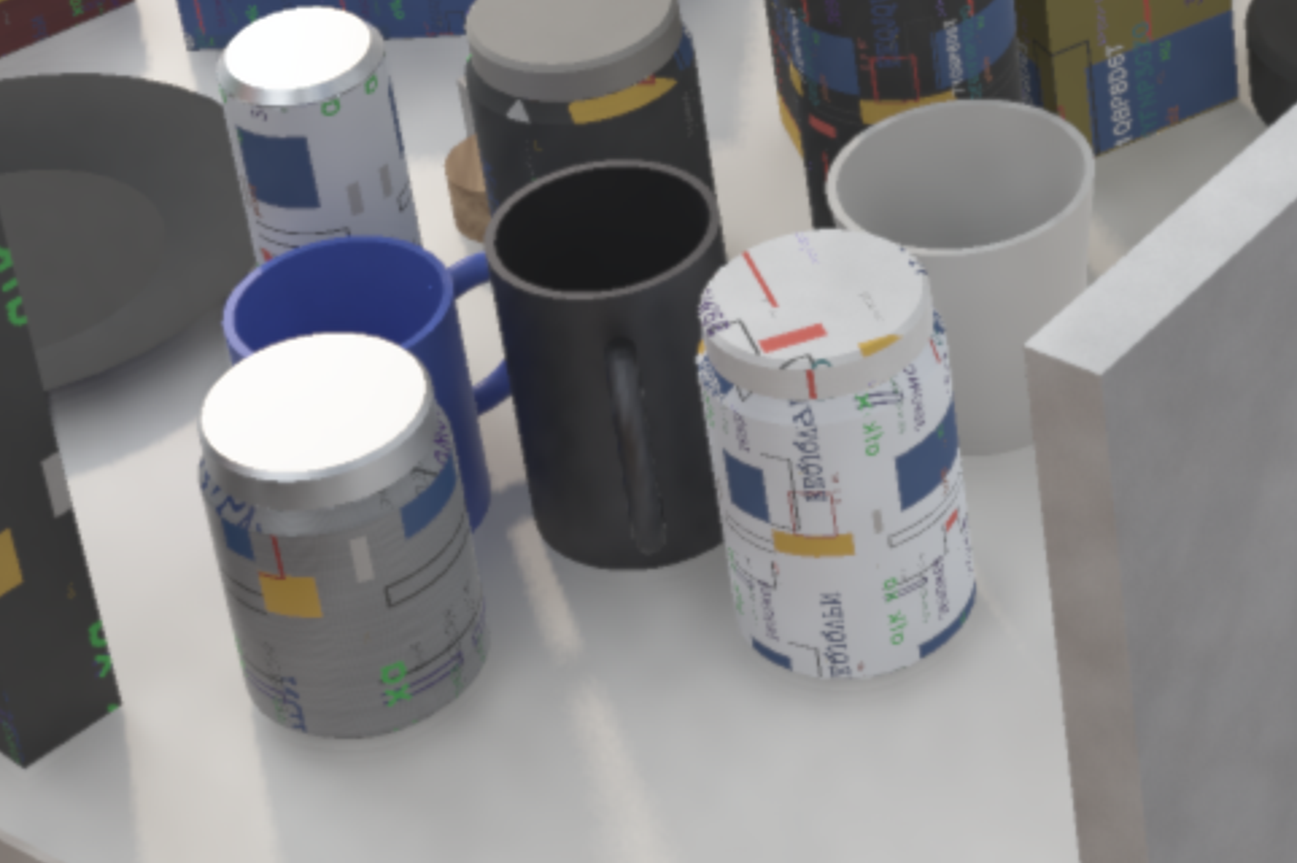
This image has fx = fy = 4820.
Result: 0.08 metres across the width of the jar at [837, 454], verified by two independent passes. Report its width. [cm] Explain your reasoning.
Physical size = 8.0 cm (given)
So the width is 8.0 cm.
